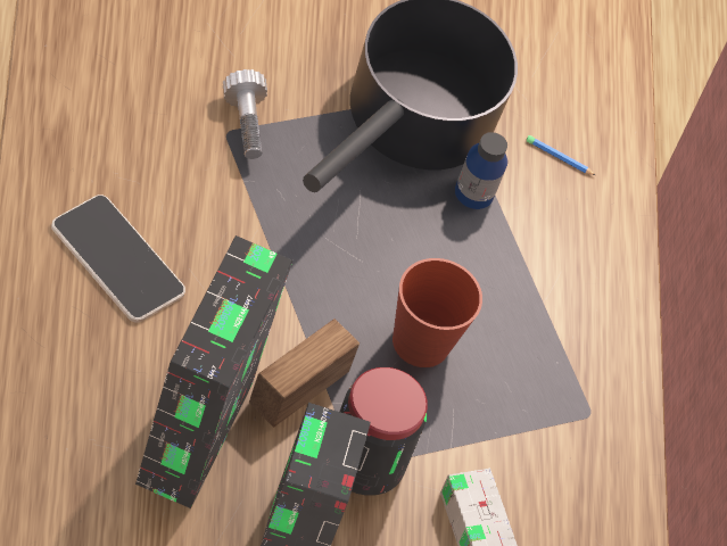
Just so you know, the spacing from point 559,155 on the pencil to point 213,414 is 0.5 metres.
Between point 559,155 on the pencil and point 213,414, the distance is 0.5 metres.
